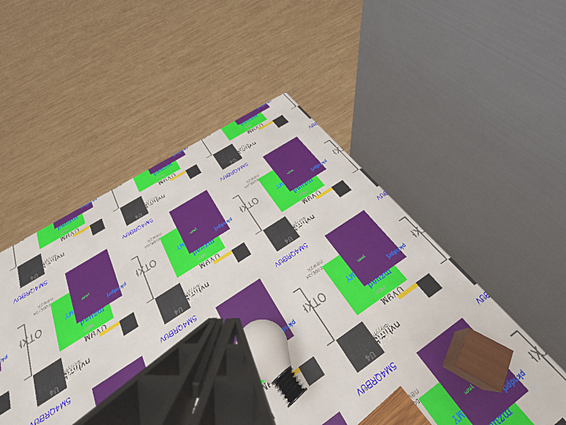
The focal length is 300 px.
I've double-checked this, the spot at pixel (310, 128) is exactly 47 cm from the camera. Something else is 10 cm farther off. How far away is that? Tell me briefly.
It works out to 57 cm.
